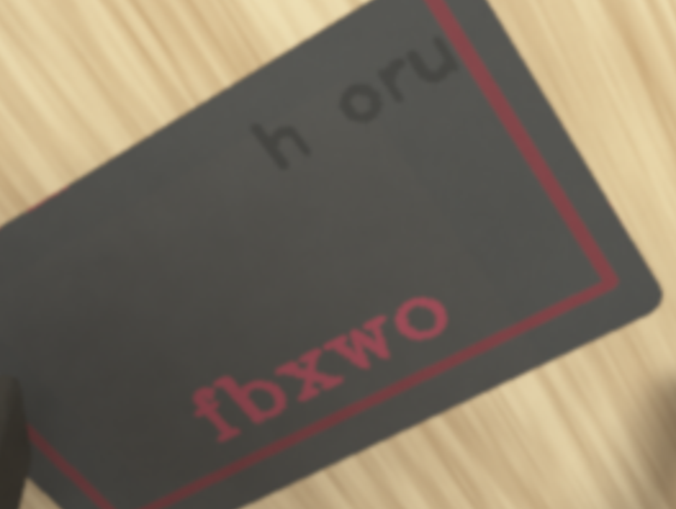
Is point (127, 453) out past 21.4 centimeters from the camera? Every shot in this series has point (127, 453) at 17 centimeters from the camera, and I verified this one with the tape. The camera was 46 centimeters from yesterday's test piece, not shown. no
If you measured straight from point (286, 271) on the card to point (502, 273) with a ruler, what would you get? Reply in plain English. Straight line: 3 centimeters.
